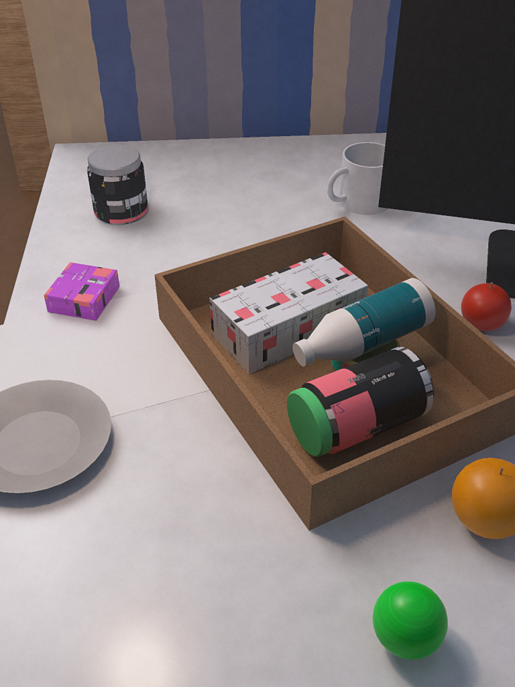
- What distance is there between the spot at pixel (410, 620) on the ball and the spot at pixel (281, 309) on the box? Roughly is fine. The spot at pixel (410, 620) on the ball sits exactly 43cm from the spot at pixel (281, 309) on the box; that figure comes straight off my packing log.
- 43cm
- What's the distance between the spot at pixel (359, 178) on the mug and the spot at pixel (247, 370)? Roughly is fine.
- Approximately 43cm
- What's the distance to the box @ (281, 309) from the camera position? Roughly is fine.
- Approximately 98cm
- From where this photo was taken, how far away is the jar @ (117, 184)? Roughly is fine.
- Approximately 120cm
